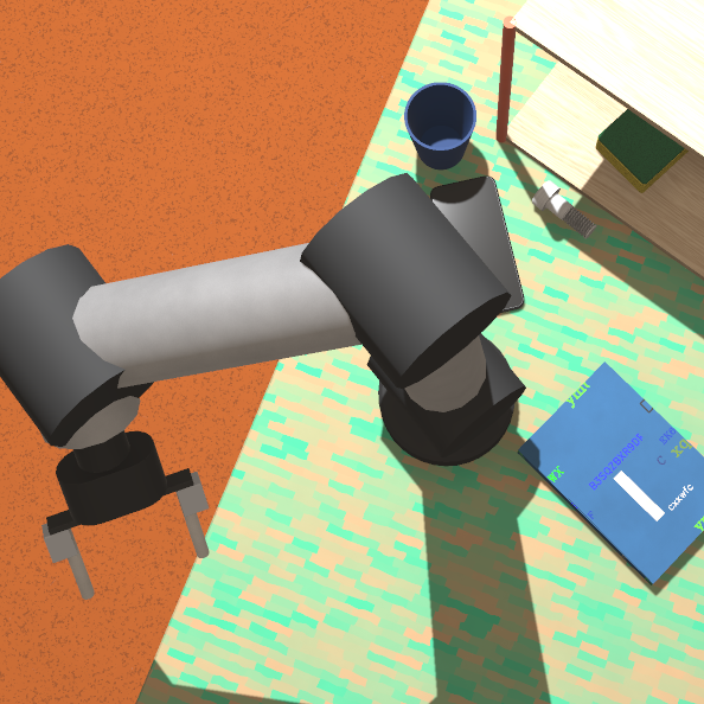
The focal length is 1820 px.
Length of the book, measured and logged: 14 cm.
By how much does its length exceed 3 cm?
11 cm.
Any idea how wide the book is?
10 cm.
